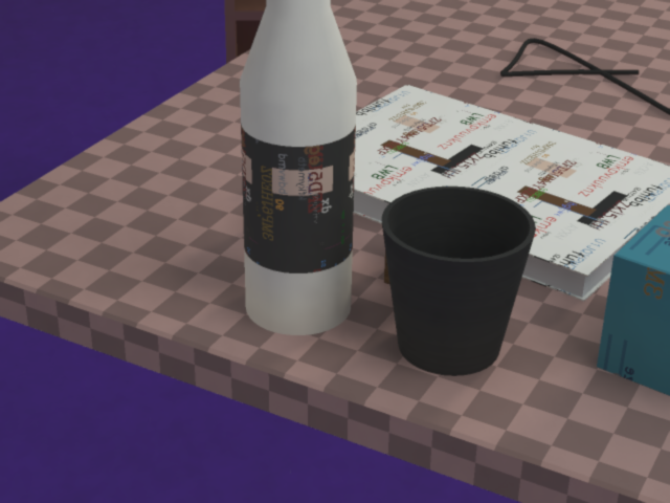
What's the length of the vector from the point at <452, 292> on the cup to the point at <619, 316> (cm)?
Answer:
My estimate is 9.1 cm.
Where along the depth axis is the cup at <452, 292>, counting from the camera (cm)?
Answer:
The depth is 61 cm.
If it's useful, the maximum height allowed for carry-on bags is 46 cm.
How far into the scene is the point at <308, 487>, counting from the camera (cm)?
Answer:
It's roughly 191.5 cm from the lens.
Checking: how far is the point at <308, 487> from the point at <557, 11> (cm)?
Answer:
That's roughly 101.2 cm.
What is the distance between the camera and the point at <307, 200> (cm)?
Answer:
It's about 63.3 cm away.
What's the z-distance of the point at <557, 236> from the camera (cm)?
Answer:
About 73.8 cm.
